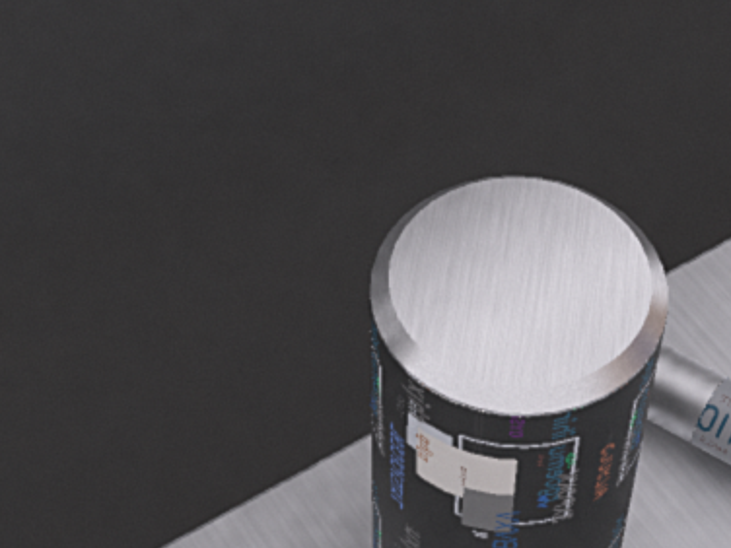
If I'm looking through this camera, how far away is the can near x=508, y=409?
40.6 cm
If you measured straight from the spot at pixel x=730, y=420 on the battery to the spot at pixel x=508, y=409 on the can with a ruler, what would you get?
13.5 cm
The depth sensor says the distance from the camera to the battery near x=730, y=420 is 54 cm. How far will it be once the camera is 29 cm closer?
25 cm
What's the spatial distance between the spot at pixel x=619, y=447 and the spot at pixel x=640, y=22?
32 cm
